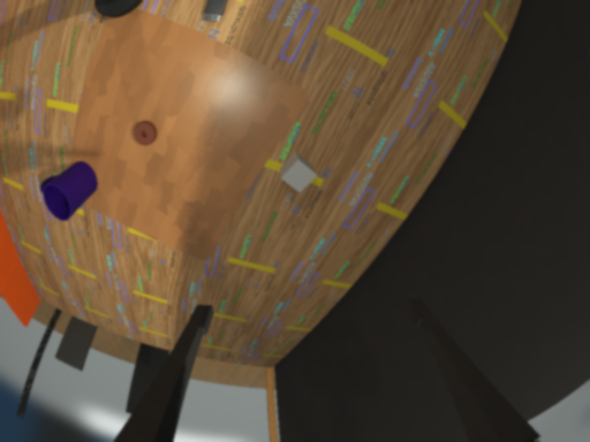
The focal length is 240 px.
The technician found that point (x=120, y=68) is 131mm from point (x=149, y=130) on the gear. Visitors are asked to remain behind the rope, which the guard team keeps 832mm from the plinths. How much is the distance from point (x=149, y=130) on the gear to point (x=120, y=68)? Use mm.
131

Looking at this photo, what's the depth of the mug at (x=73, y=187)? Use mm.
305

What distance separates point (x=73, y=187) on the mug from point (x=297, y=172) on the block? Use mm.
419

